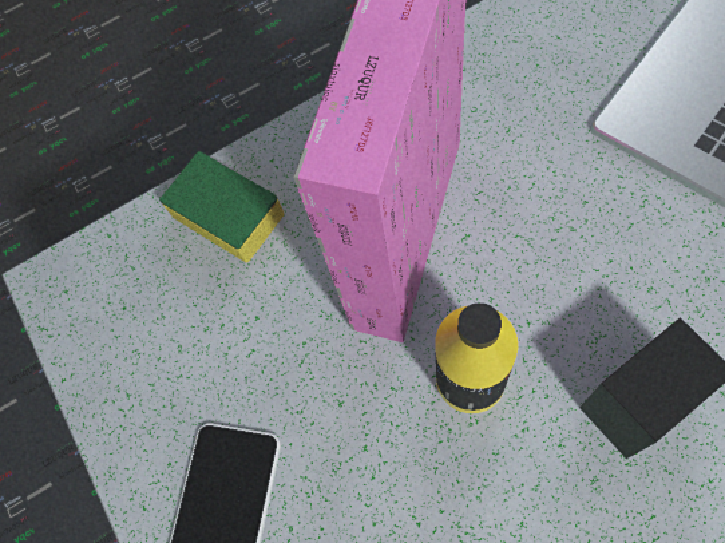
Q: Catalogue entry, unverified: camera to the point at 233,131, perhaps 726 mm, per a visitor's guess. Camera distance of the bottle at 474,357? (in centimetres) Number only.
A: 52.1
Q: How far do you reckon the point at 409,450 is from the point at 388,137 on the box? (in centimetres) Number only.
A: 32.5
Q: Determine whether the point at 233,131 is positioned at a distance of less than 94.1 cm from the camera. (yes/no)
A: No.
